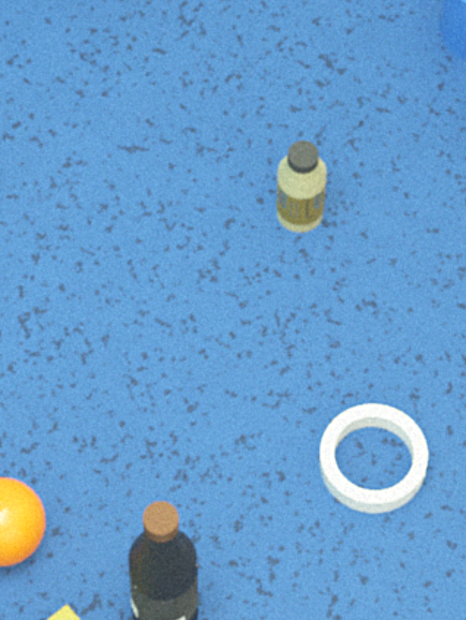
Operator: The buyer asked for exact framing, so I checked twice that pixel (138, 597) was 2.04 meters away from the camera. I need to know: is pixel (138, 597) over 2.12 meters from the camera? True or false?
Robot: False
